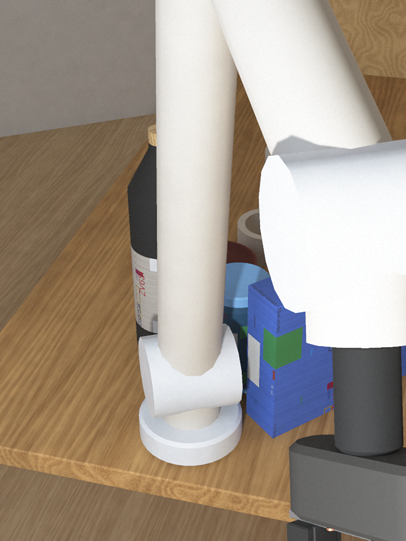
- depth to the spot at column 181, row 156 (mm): 850
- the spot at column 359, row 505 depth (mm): 548
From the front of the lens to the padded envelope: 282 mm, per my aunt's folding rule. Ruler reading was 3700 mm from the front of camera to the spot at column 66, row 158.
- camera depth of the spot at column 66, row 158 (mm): 3700
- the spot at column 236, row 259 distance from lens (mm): 1445
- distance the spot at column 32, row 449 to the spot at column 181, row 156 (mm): 458
